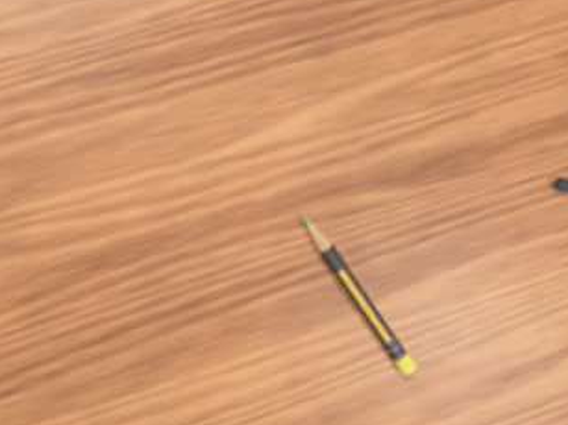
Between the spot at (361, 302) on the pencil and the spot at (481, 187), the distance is 0.088 m.
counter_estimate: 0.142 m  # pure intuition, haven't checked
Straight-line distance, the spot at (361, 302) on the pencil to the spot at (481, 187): 0.088 m.
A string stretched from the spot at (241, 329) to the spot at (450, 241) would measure 0.118 m.
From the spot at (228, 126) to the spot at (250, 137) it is 0.012 m.
